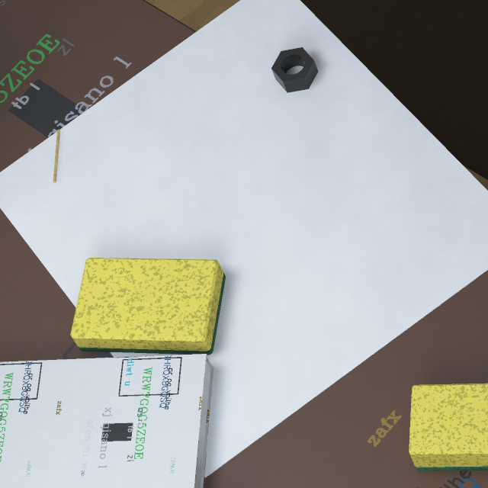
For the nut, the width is 0.04m.
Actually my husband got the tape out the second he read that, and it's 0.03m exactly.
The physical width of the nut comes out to 0.03m.
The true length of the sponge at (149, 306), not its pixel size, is 0.1m.
